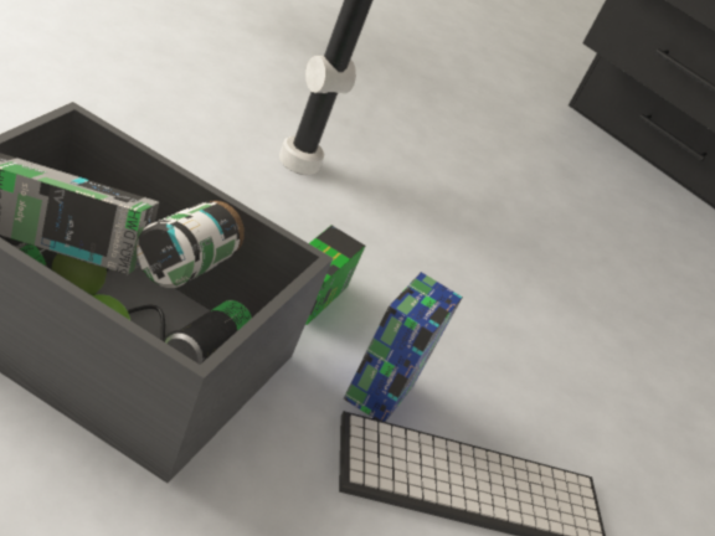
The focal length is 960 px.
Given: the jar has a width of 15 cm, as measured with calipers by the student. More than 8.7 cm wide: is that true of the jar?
yep
